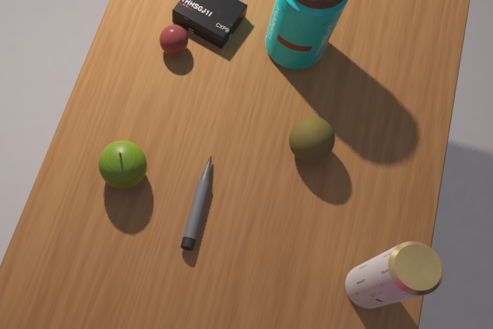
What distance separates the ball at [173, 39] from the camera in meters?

0.644

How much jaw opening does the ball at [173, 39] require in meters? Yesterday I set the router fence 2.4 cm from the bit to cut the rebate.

0.038

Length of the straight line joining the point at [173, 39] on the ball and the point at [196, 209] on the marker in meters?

0.233

